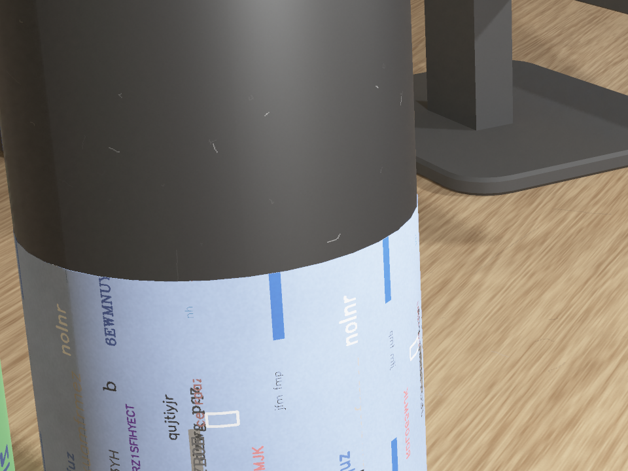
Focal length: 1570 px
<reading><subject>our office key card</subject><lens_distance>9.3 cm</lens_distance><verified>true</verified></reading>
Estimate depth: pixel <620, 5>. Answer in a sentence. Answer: The camera is separated from pixel <620, 5> by 79.6 cm.
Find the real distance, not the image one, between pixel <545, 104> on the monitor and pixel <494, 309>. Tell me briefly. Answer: Straight-line distance, pixel <545, 104> on the monitor to pixel <494, 309>: 29.4 cm.
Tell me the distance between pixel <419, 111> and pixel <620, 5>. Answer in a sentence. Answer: Measured in 3D, the distance from pixel <419, 111> to pixel <620, 5> is 17.8 cm.
